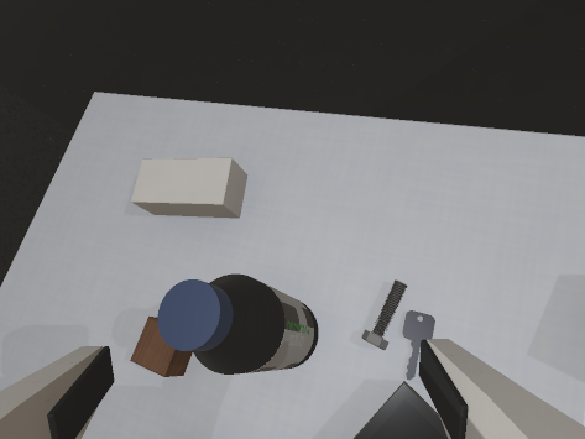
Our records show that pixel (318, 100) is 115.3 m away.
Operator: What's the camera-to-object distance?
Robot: Roughly 115.3 centimeters. The 115.3 m figure must have the wrong number or unit.
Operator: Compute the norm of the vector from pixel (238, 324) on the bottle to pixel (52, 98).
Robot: They're about 170.3 centimeters apart.
